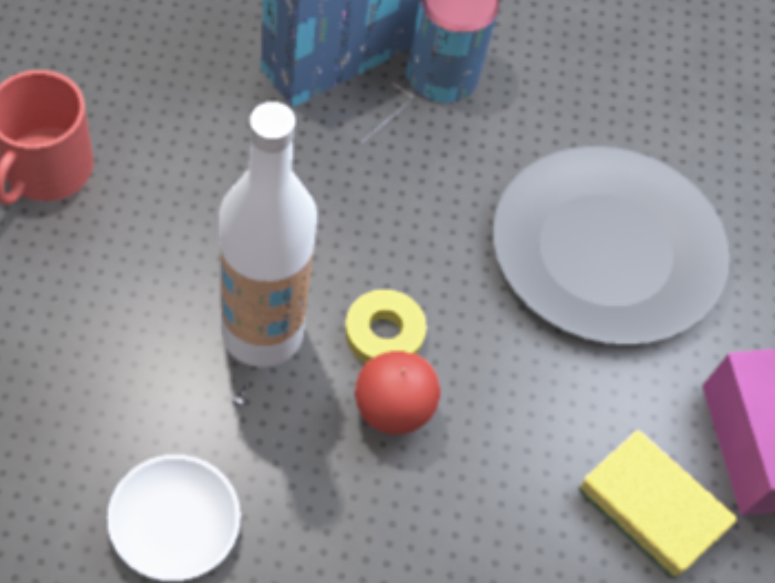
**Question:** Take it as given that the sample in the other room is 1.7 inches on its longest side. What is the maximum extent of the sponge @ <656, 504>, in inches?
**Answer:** Approx. 4.2 inches

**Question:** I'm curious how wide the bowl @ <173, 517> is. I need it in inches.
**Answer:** Approx. 4.3 inches

